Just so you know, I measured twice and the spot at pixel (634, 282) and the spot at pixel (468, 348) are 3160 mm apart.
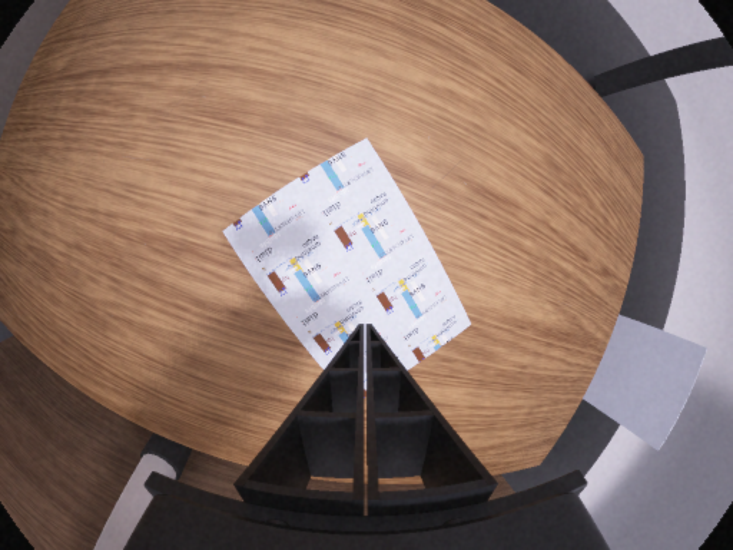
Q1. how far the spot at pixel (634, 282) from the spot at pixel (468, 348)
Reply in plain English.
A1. A straight line from the spot at pixel (634, 282) to the spot at pixel (468, 348) would be 3160 mm long.

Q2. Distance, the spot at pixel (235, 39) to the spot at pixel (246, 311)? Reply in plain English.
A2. Between the spot at pixel (235, 39) and the spot at pixel (246, 311), the distance is 467 mm.

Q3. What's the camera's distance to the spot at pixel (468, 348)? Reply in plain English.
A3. Seen from the camera, the spot at pixel (468, 348) lies at a depth of 465 mm.

